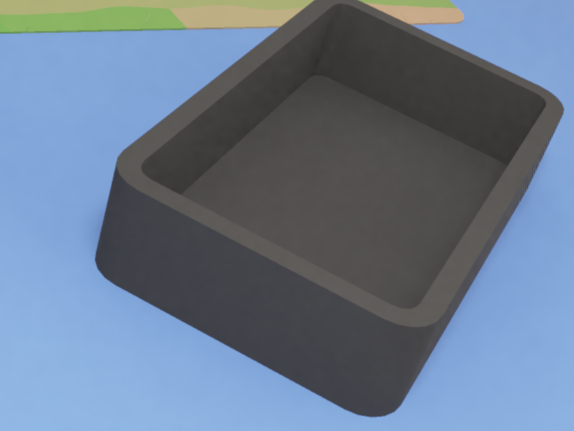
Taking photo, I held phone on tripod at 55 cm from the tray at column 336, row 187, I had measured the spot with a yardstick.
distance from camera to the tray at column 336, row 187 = 55 cm
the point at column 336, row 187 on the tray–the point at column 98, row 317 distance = 14.6 cm
